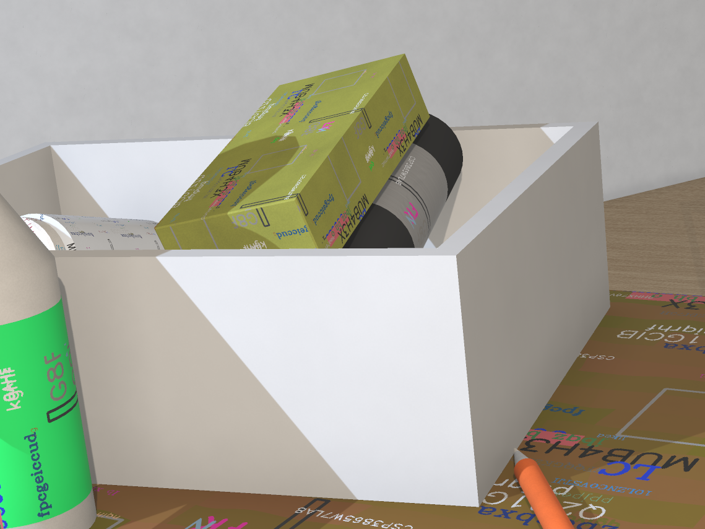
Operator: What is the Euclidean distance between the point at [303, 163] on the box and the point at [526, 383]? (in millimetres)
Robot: 161
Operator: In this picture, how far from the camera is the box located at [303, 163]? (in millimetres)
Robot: 779
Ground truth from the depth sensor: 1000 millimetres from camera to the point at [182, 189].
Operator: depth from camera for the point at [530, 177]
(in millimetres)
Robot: 771
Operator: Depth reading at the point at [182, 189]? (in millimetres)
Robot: 1000
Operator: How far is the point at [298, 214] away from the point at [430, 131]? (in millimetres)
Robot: 177
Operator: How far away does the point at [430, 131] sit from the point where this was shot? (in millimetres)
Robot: 876
